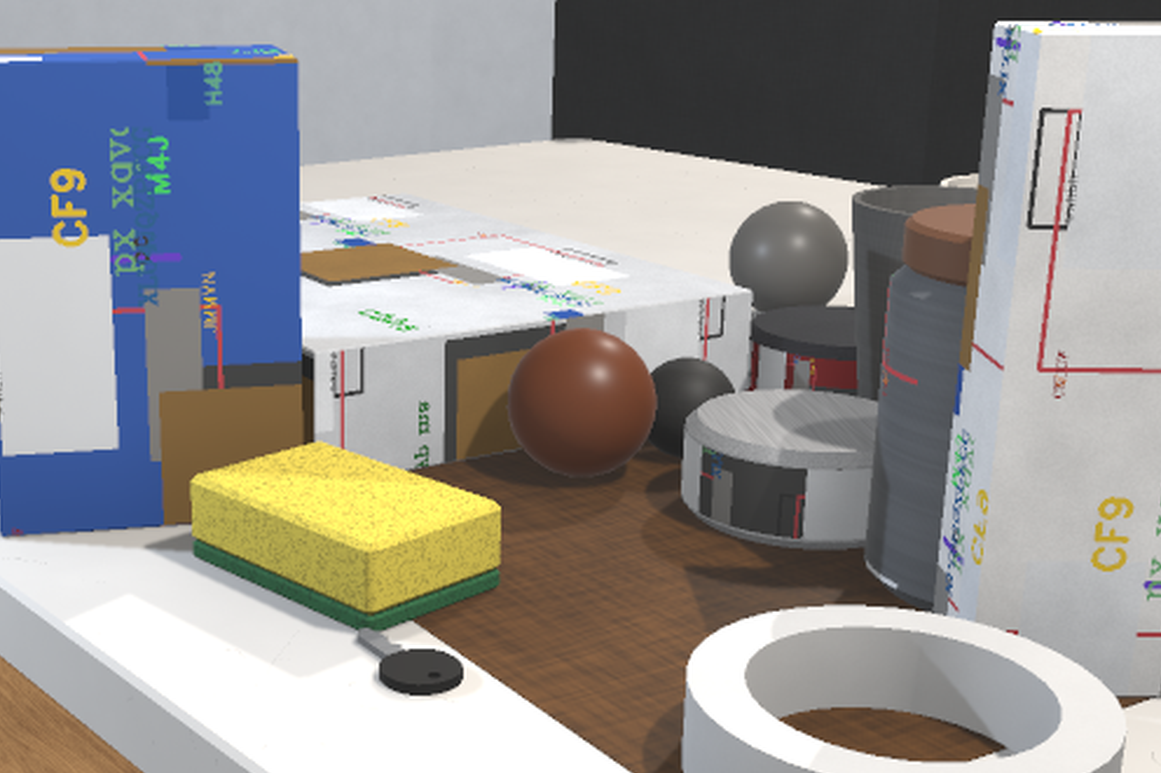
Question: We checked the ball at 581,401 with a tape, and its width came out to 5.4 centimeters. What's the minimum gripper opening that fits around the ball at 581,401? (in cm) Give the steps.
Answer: True span ~ 5.4 cm (your figure)
So the width is 5.4 cm.
